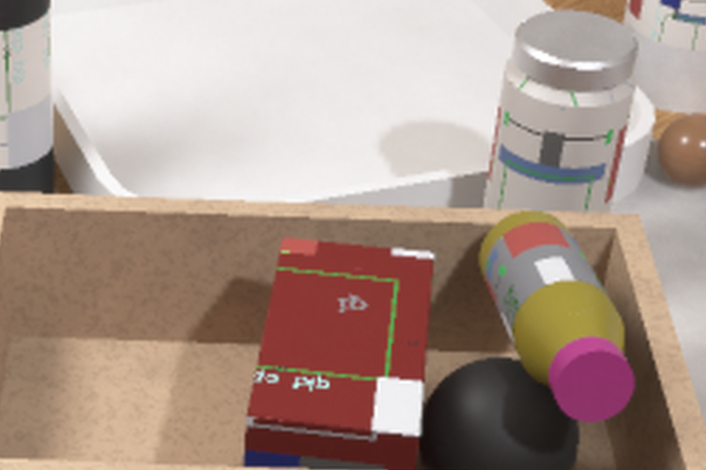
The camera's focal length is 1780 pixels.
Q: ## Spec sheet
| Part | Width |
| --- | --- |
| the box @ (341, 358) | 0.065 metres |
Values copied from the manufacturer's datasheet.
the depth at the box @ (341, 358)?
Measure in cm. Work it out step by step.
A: True size = 6.5 cm (given)
Edge pixels: (260, 351), (422, 364)
Size in pixels = sqrt((422 - 260)^2 + (364 - 351)^2) = 163 px
Distance = focal length * true size / size in pixels = 1780 * 6.5 / 163 = 71.0 cm
